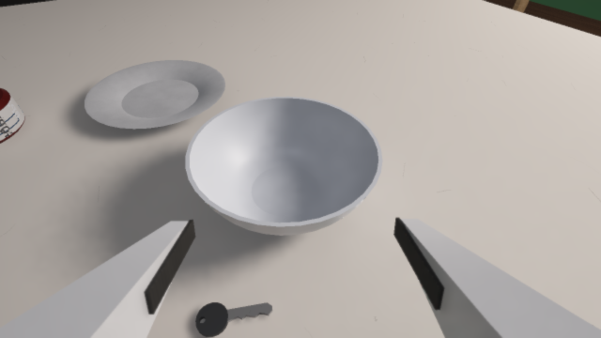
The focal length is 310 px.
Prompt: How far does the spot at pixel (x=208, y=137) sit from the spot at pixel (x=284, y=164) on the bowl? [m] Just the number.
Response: 0.076

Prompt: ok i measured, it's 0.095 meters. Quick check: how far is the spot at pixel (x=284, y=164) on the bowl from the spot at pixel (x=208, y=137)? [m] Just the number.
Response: 0.095

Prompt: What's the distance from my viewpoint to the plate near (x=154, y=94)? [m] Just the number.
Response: 0.486

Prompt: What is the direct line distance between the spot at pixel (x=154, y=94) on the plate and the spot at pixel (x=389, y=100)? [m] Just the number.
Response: 0.37

